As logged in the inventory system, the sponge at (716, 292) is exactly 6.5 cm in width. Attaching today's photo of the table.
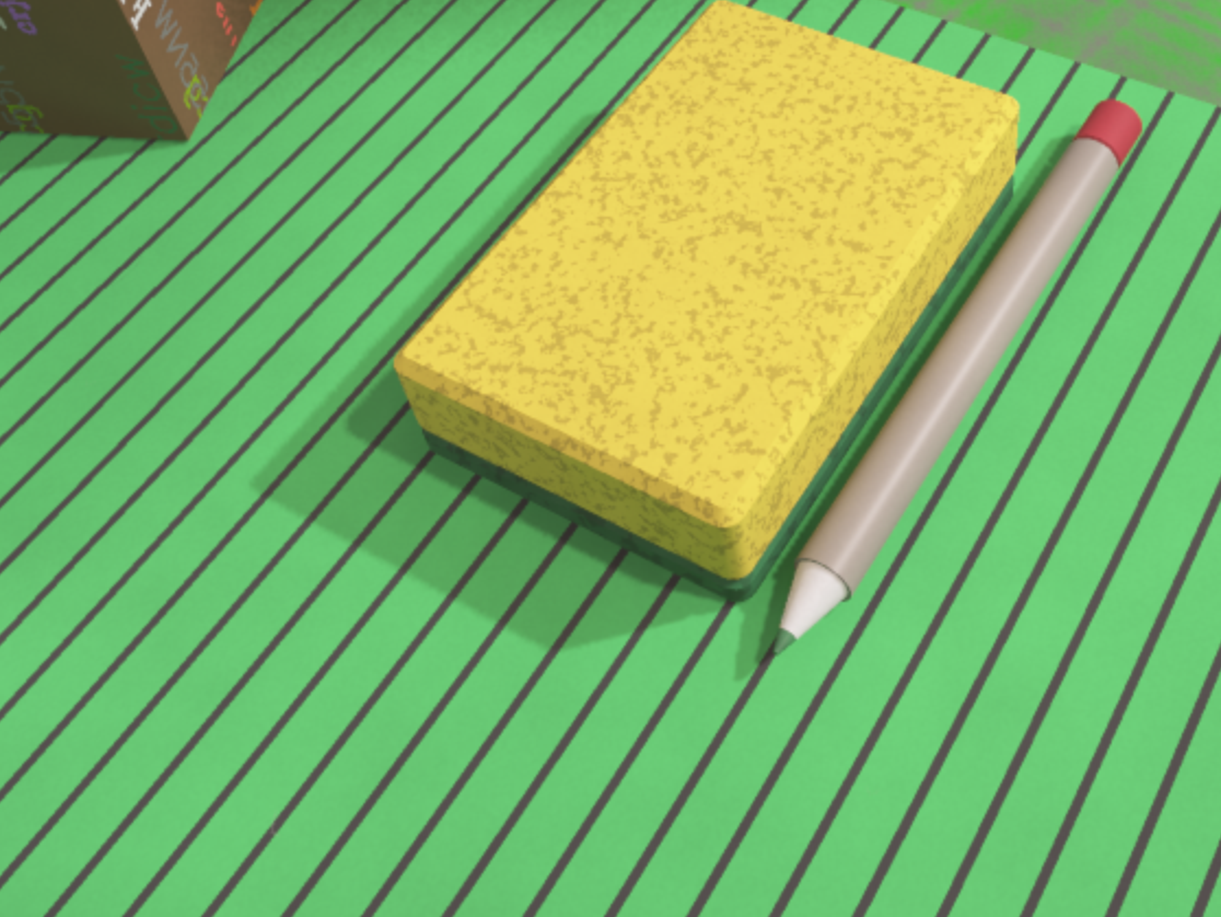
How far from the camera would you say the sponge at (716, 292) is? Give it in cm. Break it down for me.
Physical size = 6.5 cm (as stated)
Opposite edges: (563, 171), (889, 383)
Apparent size = sqrt((889 - 563)^2 + (383 - 171)^2) = 389 px
Focal length: about 1560 px
Distance = focal length * physical size / apparent size = 1560 * 6.5 / 389 = 26.1 cm
